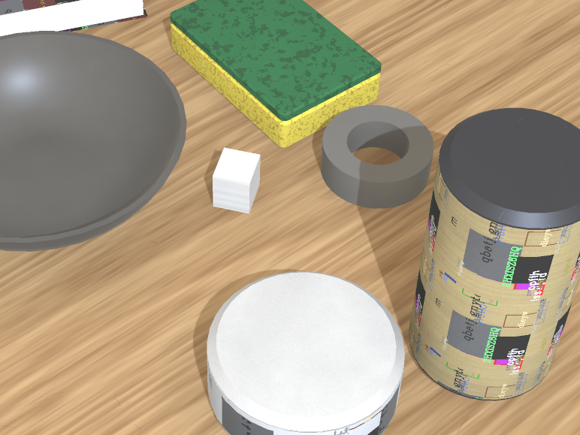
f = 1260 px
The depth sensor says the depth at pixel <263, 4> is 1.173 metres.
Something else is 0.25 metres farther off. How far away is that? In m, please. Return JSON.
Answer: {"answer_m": 1.423}
